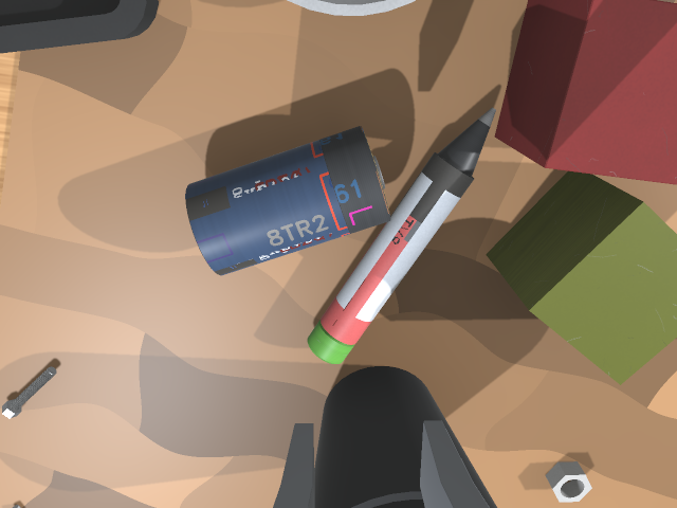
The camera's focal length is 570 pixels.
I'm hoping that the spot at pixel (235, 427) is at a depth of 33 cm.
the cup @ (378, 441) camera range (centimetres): 18.7
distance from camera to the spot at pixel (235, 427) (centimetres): 24.6
